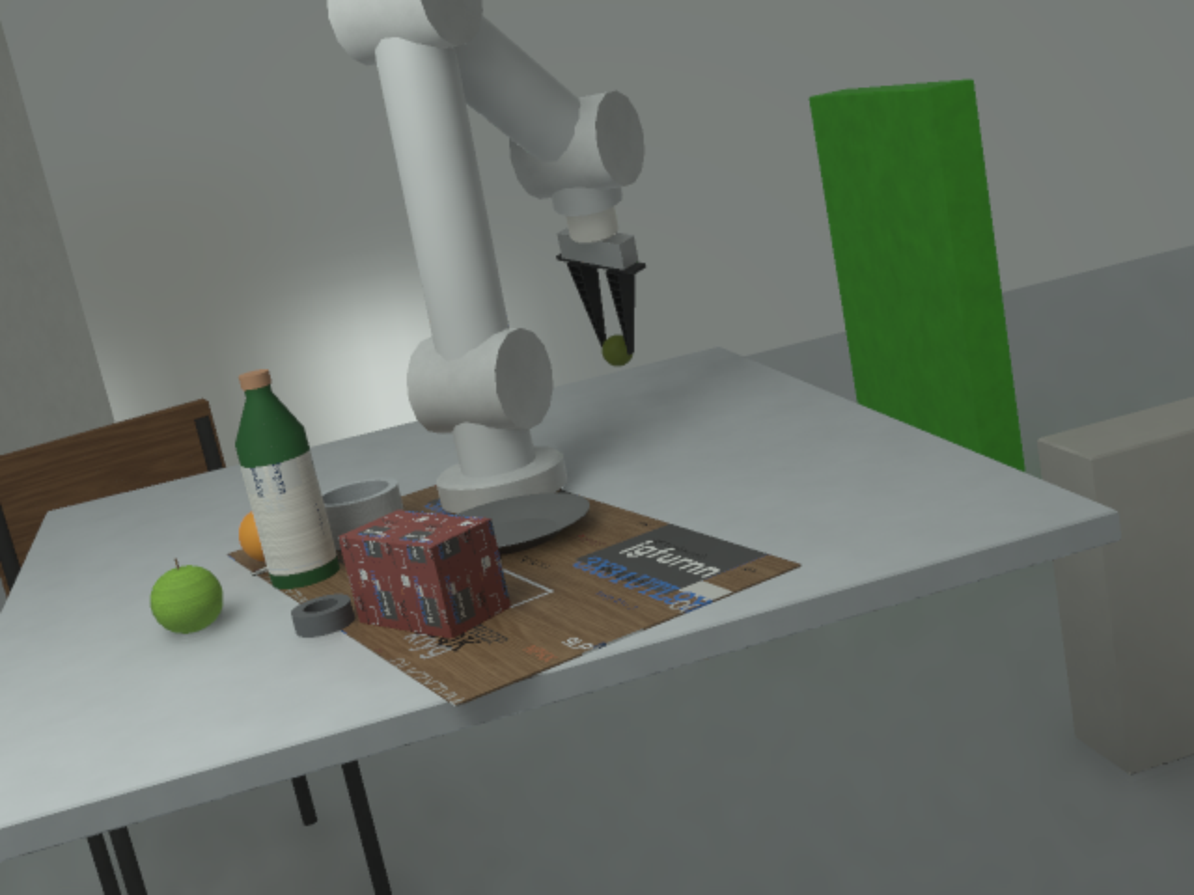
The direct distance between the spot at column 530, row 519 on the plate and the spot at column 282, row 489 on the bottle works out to 0.25m.
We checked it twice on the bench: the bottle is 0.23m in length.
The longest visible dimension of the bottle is 0.23m.
